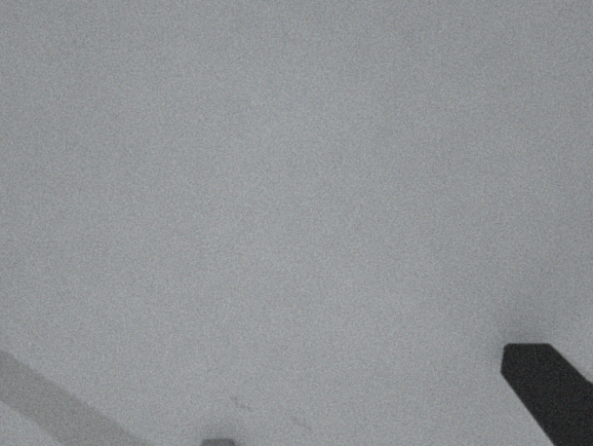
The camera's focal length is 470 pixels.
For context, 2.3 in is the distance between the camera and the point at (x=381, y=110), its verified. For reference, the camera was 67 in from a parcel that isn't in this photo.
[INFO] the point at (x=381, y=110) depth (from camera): 2.3 in
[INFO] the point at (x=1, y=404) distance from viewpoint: 2.8 in
